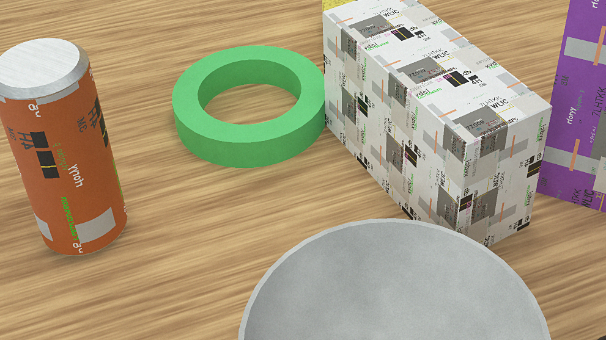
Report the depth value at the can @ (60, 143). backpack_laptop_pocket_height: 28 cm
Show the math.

Actual span ≈ 5.2 cm
Opposite edges: (16, 162), (106, 130)
Span in the image = √((106 - 16)² + (162 - 130)²) = 96 px
Focal length ≈ 800 px
Depth = focal length · actual span / span in the image = 800 · 5.2 / 96 = 43.3 cm
